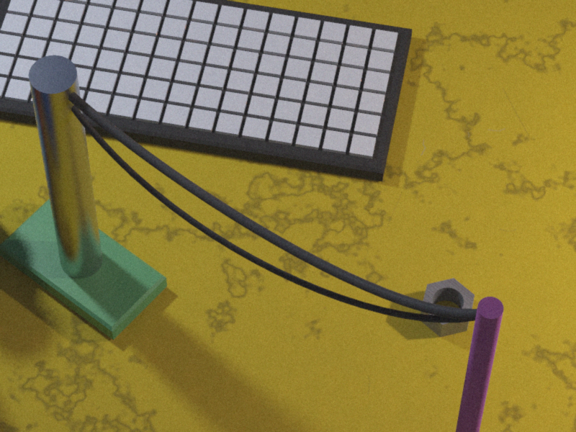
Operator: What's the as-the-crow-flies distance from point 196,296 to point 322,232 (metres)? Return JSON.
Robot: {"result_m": 0.1}
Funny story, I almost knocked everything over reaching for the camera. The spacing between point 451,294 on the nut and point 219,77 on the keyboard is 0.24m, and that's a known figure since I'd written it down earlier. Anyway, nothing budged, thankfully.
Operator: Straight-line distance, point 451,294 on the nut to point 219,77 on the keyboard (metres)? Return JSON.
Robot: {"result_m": 0.24}
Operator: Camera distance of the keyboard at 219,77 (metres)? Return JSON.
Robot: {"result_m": 1.41}
